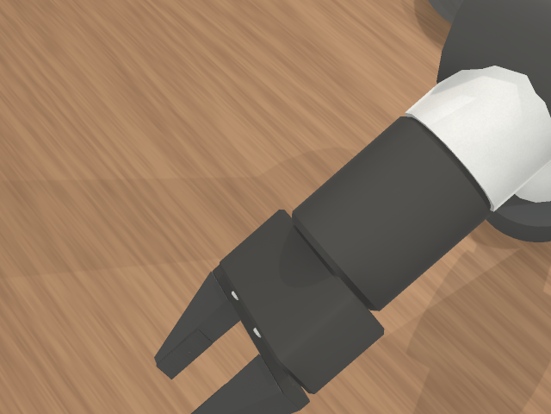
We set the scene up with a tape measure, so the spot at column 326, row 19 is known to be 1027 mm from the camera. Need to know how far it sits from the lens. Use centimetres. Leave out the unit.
102.7
